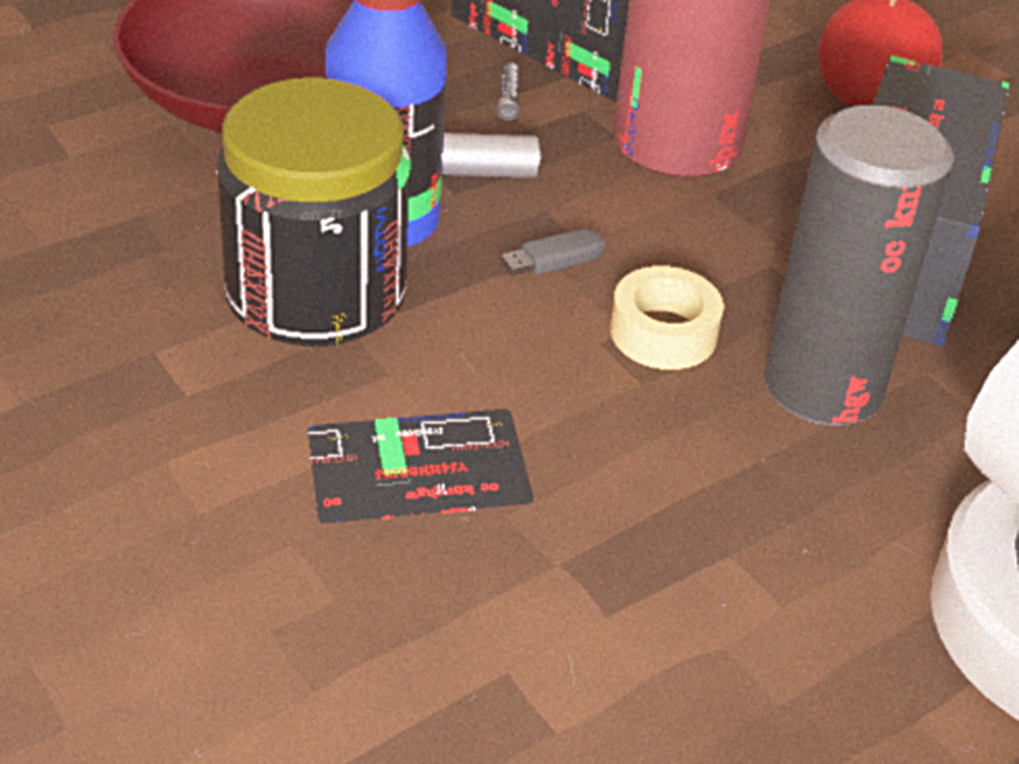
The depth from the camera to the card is 25.1 in.
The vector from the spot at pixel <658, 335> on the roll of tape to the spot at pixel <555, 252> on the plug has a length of 3.1 in.
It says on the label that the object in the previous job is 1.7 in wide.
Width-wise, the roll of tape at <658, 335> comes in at 1.9 in.
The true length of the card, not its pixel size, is 3.4 in.
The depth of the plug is 29.1 in.
